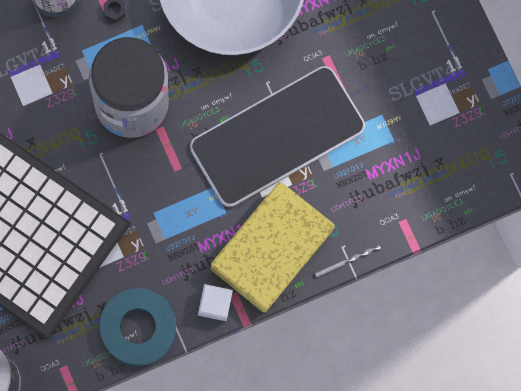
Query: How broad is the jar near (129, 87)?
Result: around 0.07 metres
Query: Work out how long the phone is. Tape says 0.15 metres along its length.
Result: 0.15 metres
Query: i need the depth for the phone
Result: around 1.5 metres
